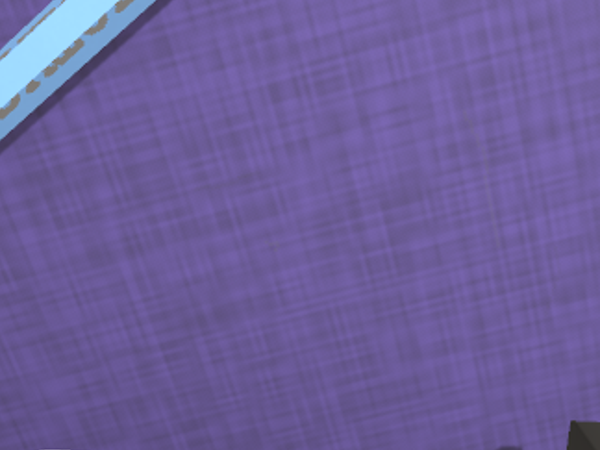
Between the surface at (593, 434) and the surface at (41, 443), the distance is 9.1 cm.
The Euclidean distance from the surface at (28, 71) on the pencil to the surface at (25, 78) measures 0.1 cm.
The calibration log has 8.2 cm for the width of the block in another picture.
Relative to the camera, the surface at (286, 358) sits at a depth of 10.8 cm.
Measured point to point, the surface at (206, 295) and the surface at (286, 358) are 1.7 cm apart.
